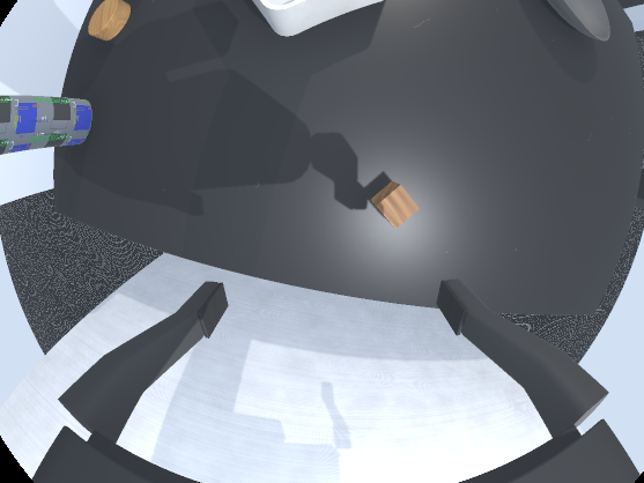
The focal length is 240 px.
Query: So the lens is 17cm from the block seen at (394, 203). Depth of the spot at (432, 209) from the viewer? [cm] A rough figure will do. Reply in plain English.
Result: Seen from the camera, the spot at (432, 209) lies at a depth of 20cm.
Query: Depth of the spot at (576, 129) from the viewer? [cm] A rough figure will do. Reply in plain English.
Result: The range from the camera to the spot at (576, 129) is 16cm.
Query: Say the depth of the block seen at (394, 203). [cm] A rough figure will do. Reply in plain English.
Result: Seen from the camera, the block seen at (394, 203) lies at a depth of 17cm.
